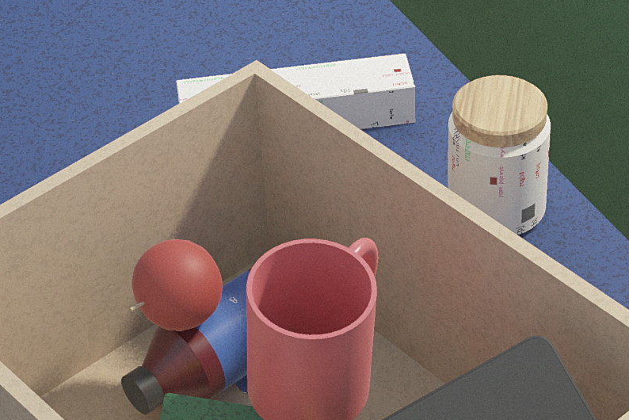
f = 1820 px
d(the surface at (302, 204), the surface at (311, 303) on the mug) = 153 millimetres.
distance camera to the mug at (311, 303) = 1143 millimetres.
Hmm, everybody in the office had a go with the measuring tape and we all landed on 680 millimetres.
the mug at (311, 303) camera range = 680 millimetres.
